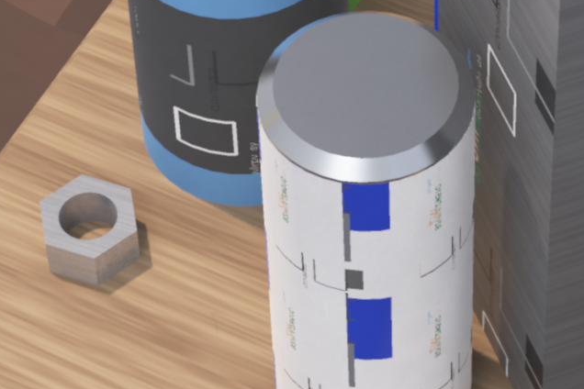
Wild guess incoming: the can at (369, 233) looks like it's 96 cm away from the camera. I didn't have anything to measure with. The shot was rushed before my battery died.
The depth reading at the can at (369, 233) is 84 cm.
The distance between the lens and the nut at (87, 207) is 97 cm.
